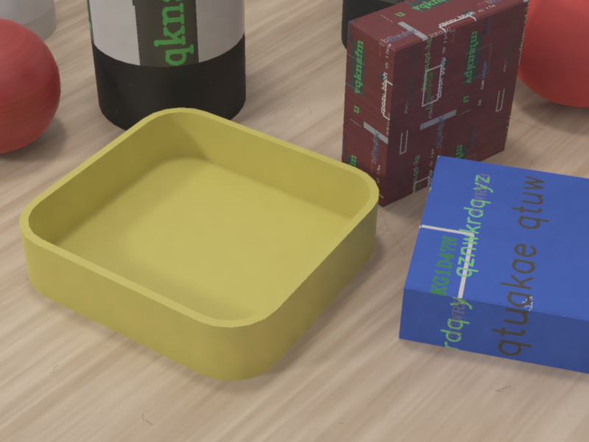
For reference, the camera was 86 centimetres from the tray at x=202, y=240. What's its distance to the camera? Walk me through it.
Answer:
Depth ~ 86.0 cm (given)
So the depth is 86.0 cm.
